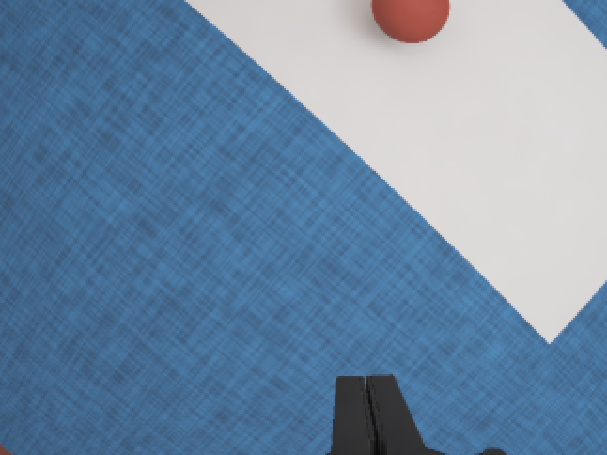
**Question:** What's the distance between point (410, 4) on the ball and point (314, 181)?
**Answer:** 15 cm

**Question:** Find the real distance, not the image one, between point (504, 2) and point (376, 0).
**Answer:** 12 cm

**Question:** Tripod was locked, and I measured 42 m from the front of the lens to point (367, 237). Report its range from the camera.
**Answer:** It looks closer to 42 cm, so I'd double-check that 42 m.

